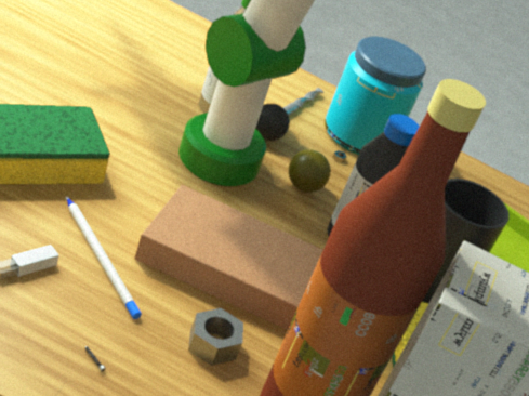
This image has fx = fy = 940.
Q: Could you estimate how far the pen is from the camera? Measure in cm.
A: 77 cm
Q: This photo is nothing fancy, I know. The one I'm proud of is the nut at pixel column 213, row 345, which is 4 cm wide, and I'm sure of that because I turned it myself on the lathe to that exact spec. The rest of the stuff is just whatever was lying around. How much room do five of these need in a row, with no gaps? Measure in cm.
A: 20 cm
